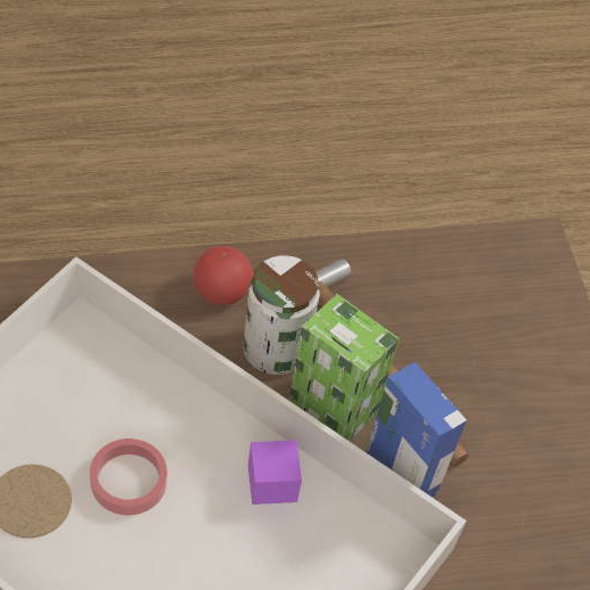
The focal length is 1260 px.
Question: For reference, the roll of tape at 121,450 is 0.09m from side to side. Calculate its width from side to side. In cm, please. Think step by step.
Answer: True size ≈ 9.0 cm (given)
There's nothing to calculate: the width is 9.0 cm.
